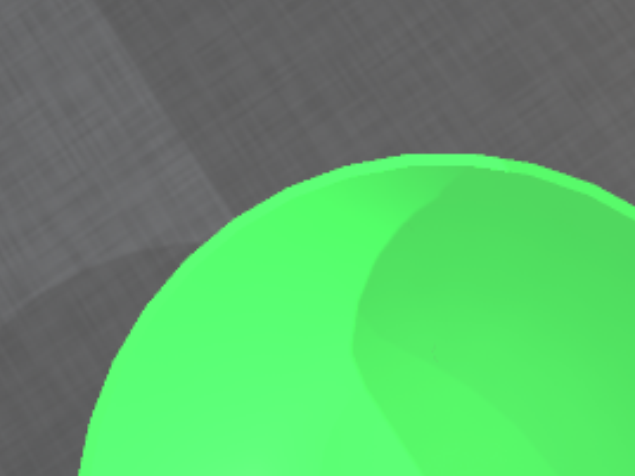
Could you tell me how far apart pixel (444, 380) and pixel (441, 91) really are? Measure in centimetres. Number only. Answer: 8.9
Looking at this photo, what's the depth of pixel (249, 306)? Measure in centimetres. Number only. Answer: 23.4
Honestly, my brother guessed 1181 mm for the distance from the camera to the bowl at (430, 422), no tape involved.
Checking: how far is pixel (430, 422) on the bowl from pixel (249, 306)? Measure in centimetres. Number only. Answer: 6.4
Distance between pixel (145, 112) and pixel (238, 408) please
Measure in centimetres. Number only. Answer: 10.1
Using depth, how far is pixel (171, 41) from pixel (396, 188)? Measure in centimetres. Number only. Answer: 10.6
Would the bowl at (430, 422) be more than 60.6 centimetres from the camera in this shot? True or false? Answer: false
